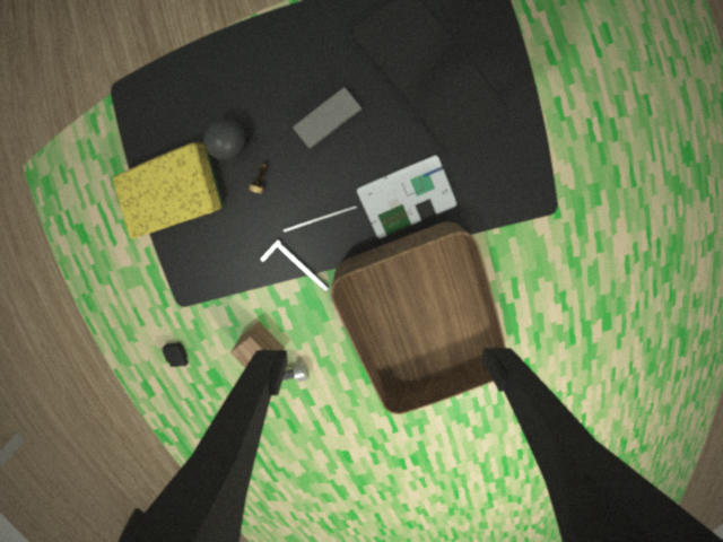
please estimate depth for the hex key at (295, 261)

It's roughly 367mm from the lens.

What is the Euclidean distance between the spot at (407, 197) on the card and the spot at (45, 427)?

I'd say 2131mm.

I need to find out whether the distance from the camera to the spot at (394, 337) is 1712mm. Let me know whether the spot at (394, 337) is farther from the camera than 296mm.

Yes

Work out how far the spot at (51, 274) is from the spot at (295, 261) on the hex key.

About 1268mm apart.

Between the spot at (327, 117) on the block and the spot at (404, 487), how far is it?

About 505mm, straight-line.

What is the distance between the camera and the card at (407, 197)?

Somewhere near 352mm.

